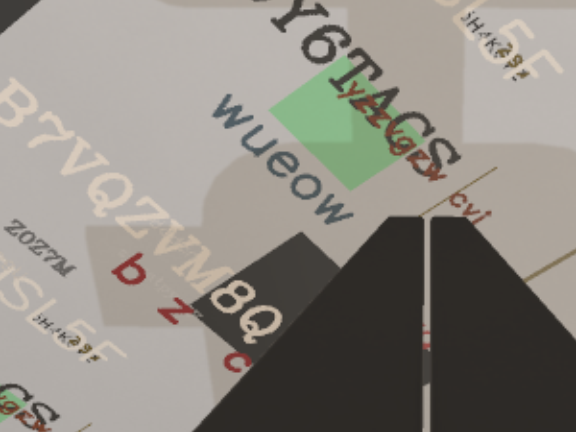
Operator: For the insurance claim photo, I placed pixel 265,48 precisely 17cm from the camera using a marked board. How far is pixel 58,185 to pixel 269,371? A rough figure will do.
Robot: 9cm
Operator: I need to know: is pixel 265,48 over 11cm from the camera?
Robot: yes
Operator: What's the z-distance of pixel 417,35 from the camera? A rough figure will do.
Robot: 17cm
